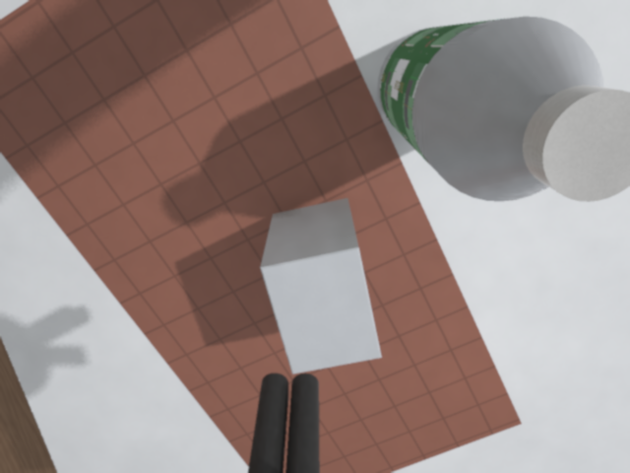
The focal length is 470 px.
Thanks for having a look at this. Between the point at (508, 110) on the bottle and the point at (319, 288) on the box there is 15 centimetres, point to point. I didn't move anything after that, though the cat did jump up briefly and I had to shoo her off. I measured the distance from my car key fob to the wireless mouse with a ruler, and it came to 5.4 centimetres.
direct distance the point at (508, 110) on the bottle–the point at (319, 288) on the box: 15 centimetres
